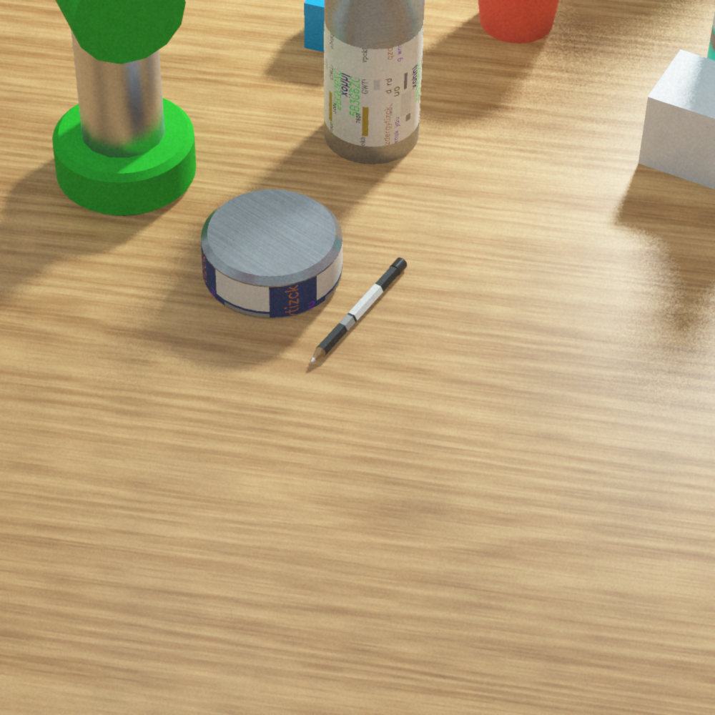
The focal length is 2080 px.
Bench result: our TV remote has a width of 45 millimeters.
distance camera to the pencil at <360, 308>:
1237 millimeters
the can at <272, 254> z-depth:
1229 millimeters
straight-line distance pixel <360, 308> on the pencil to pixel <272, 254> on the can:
62 millimeters
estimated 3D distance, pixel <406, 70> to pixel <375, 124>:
43 millimeters
